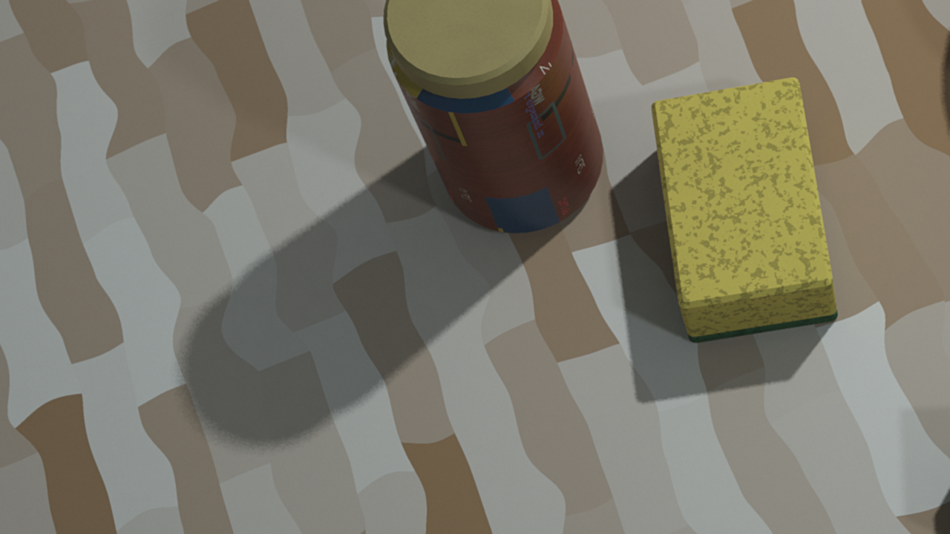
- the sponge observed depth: 1016 mm
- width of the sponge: 61 mm
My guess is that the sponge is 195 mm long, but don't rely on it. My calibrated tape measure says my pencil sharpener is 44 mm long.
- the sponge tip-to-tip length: 101 mm
